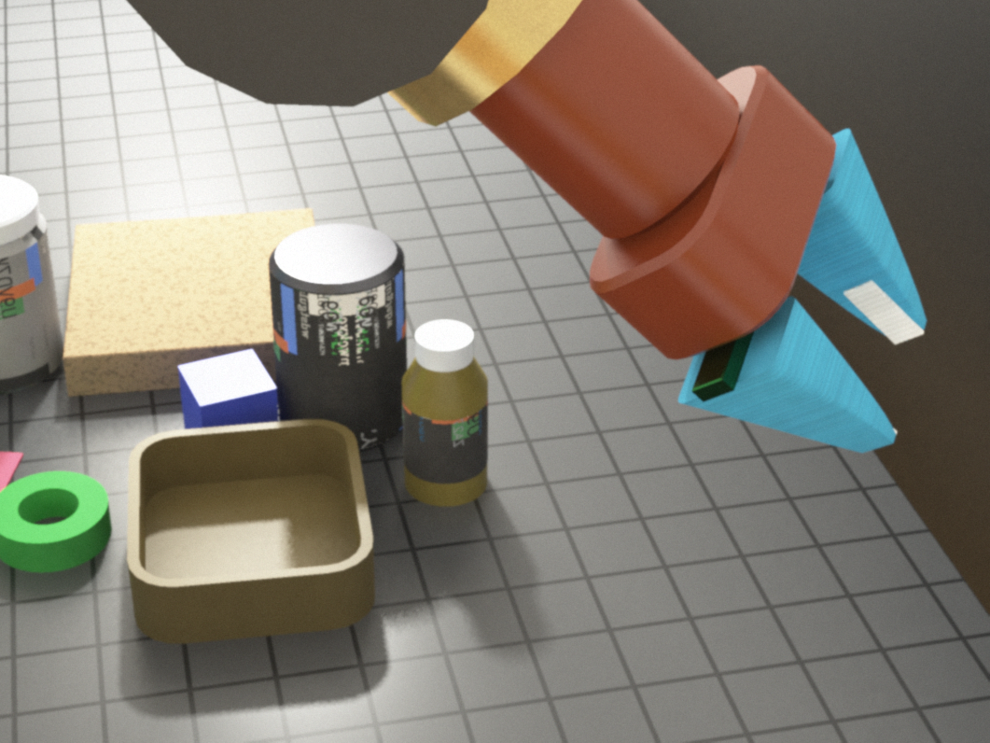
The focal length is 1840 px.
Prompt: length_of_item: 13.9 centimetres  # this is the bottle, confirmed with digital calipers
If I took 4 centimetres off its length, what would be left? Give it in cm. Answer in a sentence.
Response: Going by the figure you gave, it's 9.9 centimetres.

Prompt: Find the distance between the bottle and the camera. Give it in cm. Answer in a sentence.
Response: It's 131.4 centimetres away.

